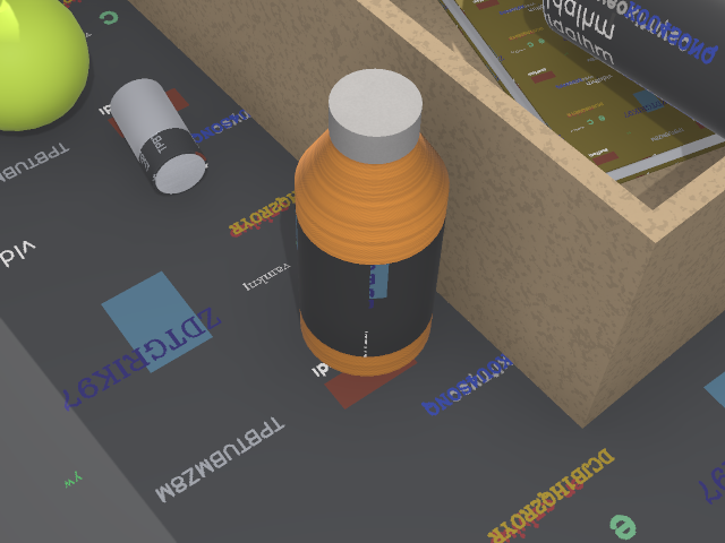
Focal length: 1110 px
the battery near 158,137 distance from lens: 482 millimetres.
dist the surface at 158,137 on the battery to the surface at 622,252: 221 millimetres.
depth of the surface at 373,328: 416 millimetres.
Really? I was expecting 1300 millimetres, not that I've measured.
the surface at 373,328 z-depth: 416 millimetres.
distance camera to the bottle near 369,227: 370 millimetres.
